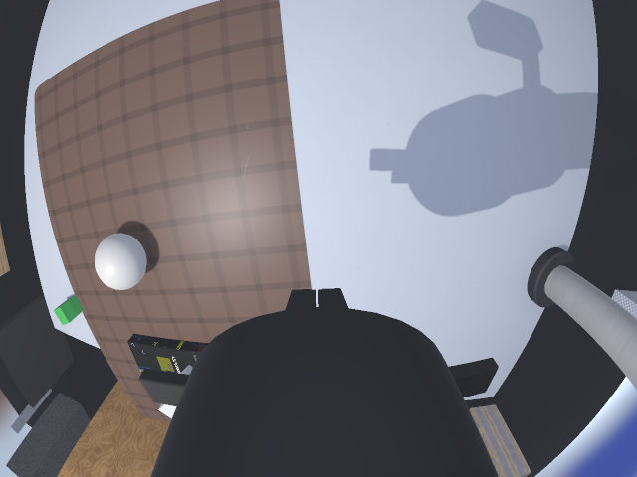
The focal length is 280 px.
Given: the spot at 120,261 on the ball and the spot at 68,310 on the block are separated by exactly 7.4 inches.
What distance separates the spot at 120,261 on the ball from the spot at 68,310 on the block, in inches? 7.4
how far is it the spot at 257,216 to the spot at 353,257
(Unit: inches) 4.1
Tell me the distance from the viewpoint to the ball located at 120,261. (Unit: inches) 8.8
